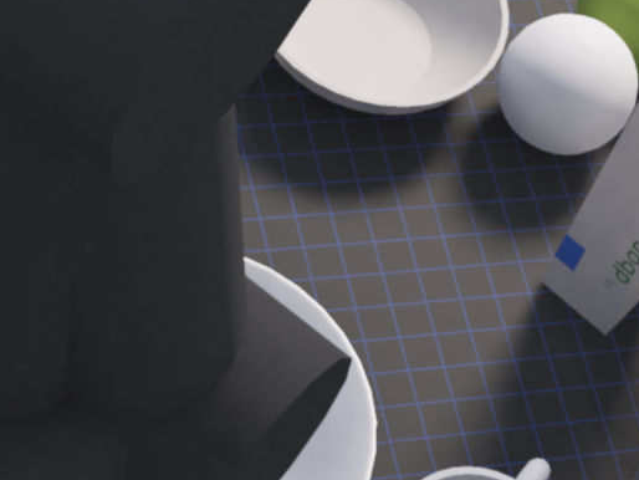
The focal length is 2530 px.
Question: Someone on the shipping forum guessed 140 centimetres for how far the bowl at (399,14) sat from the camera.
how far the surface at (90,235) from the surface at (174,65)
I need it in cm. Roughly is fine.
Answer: Taking depth into account, the surface at (90,235) and the surface at (174,65) are 9 centimetres apart.

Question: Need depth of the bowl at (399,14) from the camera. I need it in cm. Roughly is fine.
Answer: Seen from the camera, the bowl at (399,14) lies at a depth of 123 centimetres.

